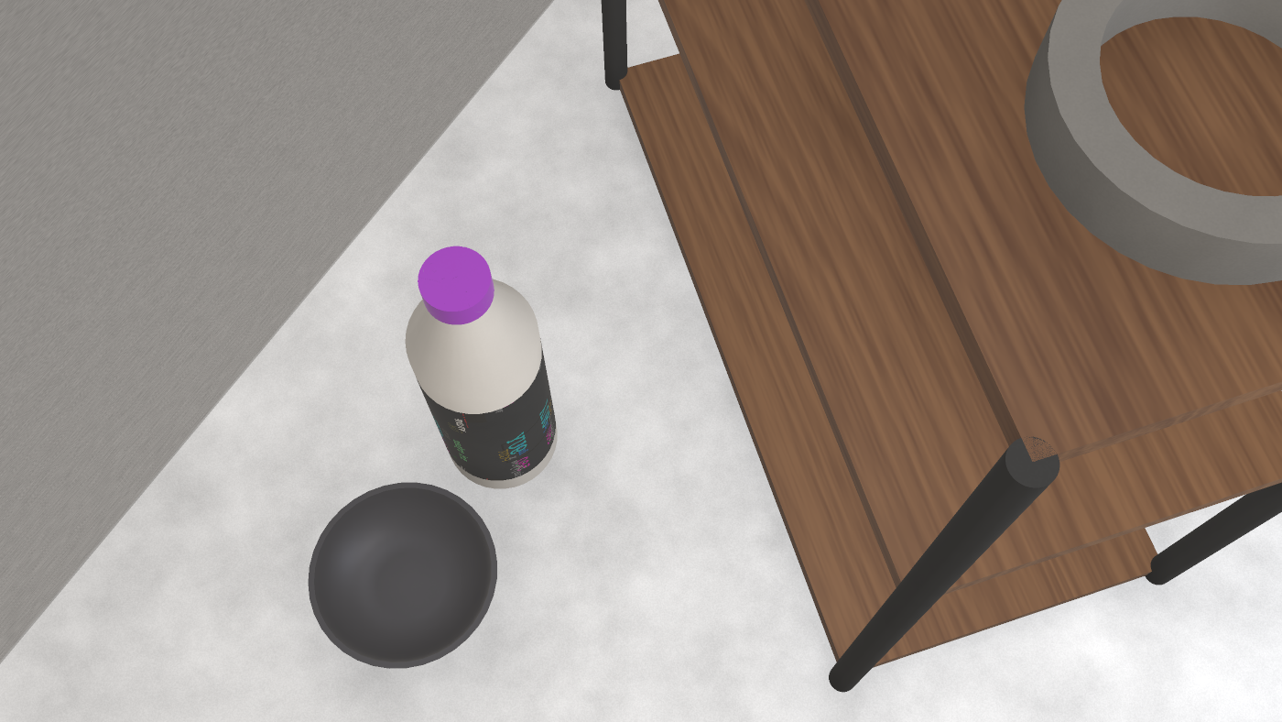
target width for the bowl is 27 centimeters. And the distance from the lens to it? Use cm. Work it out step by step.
Actual size ≈ 9.5 cm
Edges: (334, 644), (471, 506)
Apparent size = sqrt((471 - 334)^2 + (644 - 506)^2) = 194 px
Focal length ≈ 1290 px
Depth = focal length * actual size / apparent size = 1290 * 9.5 / 194 = 63.2 cm
